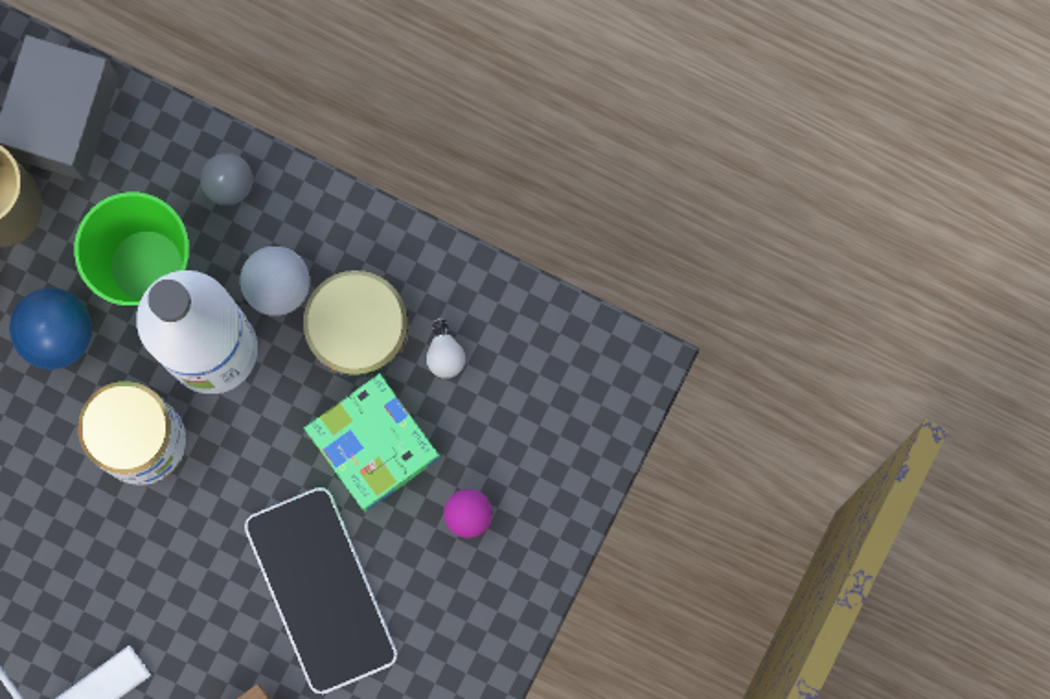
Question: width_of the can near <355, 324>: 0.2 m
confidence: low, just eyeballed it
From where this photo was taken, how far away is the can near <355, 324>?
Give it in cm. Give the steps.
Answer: True span ~ 8.4 cm
Edge pixels: (304, 323), (407, 323)
Span in pixels = 407 - 304 = 103 px
Focal length ~ 3500 px
Distance from the camera = focal length * true span / span in pixels = 3500 * 8.4 / 103 = 285.4 cm
